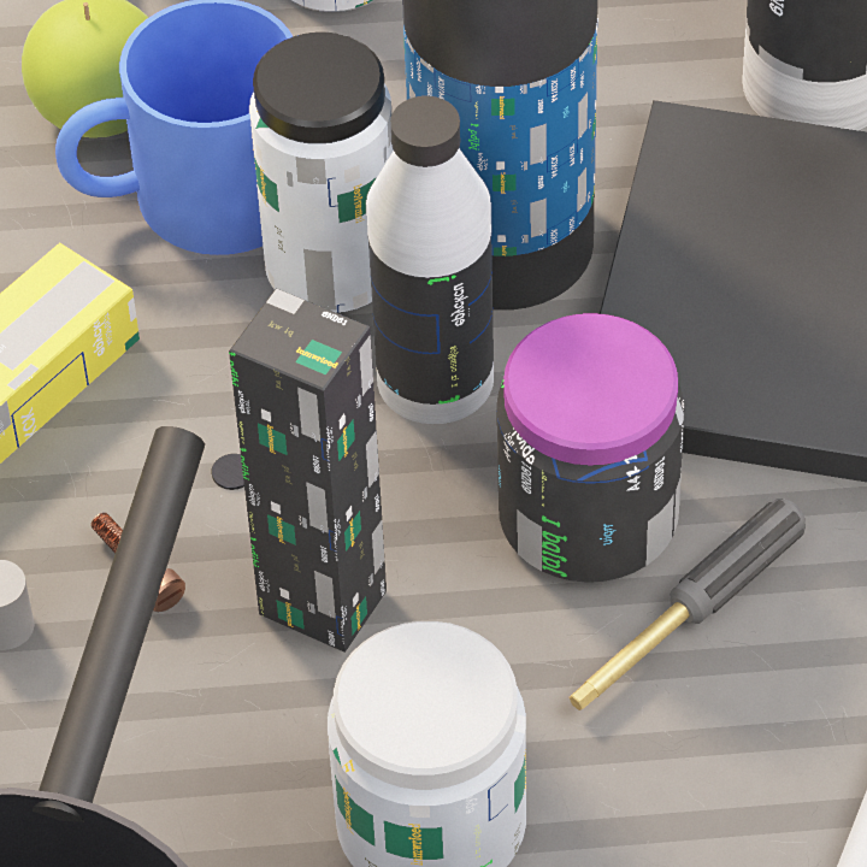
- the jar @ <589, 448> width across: 0.08 m
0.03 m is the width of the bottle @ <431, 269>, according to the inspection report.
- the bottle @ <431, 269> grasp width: 0.03 m
